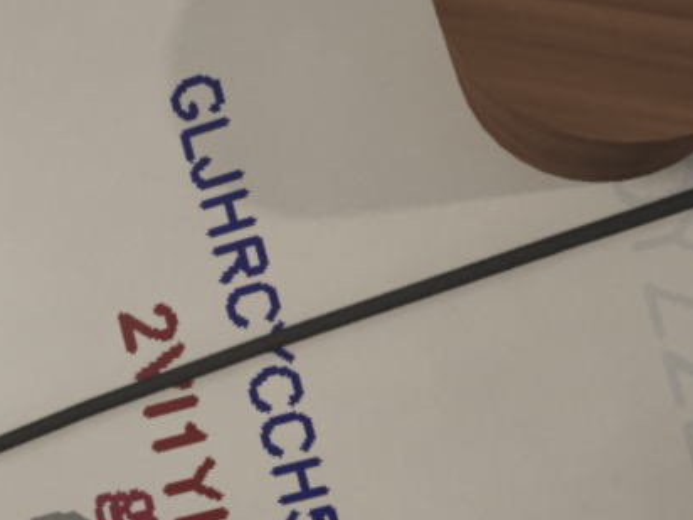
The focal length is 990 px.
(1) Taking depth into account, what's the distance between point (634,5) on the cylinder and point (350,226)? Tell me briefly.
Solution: About 7cm.
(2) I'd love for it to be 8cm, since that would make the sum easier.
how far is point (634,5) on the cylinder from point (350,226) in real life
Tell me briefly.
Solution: Looks like 7cm.
